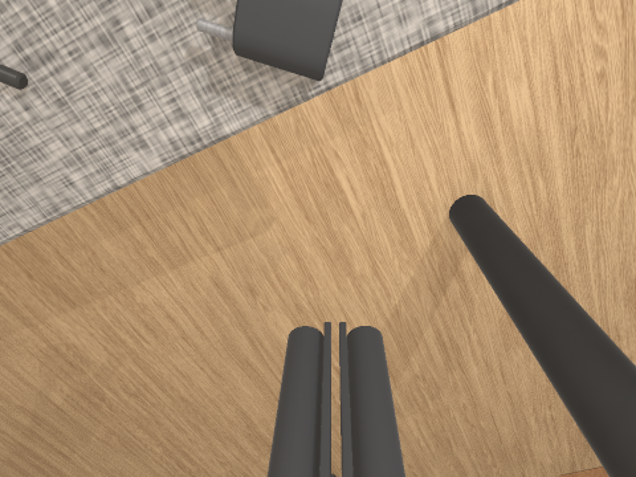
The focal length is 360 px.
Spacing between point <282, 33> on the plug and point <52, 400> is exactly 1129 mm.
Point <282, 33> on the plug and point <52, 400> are 1129 mm apart.
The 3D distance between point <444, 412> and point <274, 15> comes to 976 mm.
